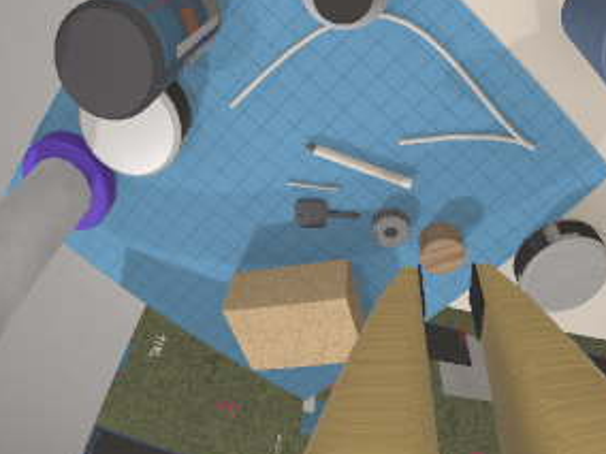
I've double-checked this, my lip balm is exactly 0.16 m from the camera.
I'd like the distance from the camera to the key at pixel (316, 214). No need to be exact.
Depth: 0.42 m.
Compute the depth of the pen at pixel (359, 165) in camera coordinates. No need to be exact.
About 0.39 m.
